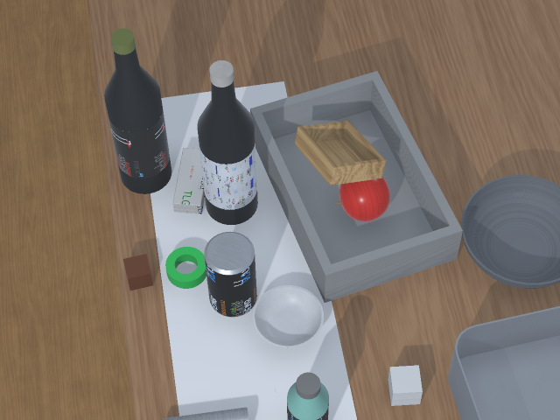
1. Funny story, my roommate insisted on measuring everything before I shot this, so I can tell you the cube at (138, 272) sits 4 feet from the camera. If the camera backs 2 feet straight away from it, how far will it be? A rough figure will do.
That would be 6 feet.
